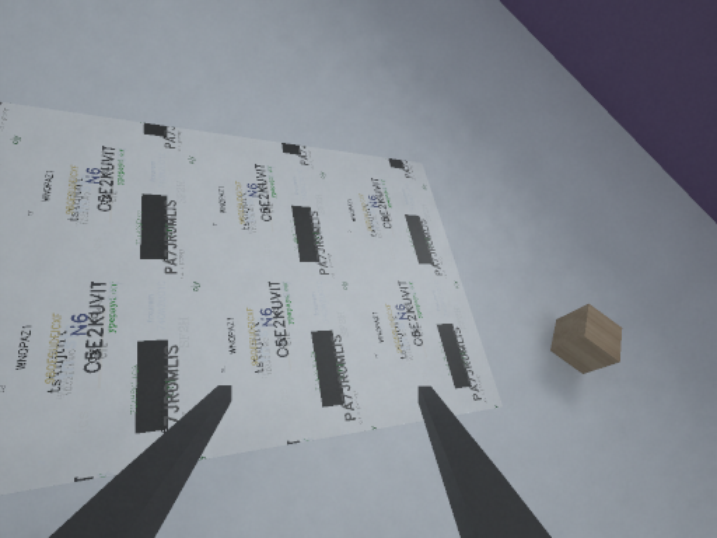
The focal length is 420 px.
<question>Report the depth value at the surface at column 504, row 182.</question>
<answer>Around 0.408 metres</answer>
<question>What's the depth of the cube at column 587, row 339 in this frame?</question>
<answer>Around 0.3 metres</answer>
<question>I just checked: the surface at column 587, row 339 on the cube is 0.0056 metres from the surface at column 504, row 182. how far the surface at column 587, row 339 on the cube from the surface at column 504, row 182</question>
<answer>About 0.173 metres, going by the photo. Is 0.0056 metres a typo?</answer>
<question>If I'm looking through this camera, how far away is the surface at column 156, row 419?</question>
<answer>Around 0.199 metres</answer>
